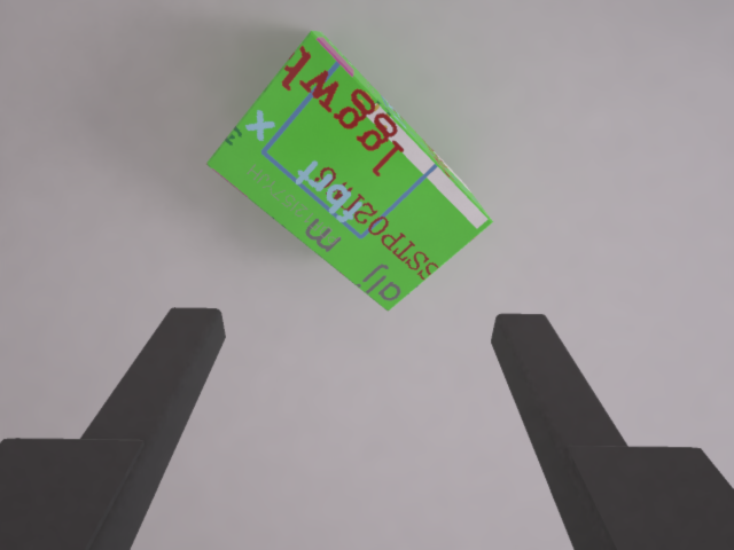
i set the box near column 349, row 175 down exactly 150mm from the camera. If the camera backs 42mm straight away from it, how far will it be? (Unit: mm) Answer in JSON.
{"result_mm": 192}
